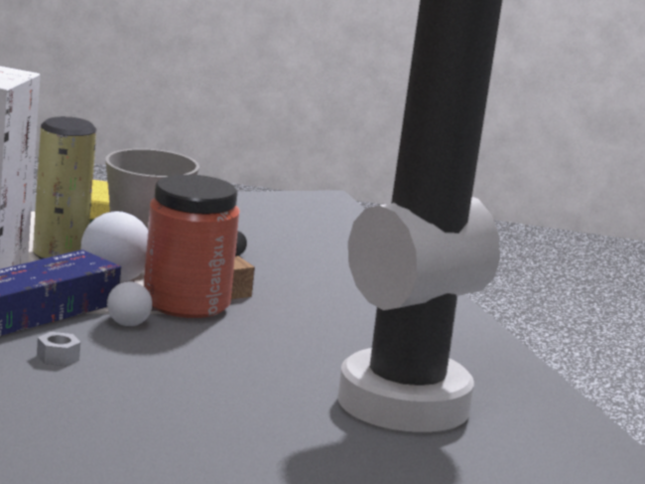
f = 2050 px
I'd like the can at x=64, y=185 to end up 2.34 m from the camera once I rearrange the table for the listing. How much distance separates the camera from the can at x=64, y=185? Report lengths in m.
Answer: 1.94
